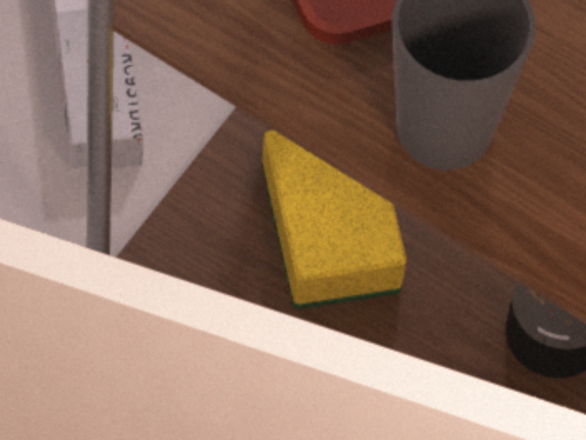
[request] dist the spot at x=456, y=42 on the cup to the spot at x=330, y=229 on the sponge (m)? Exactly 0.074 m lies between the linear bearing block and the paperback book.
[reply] 0.3 m
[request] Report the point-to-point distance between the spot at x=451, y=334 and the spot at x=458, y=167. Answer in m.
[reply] 0.3 m
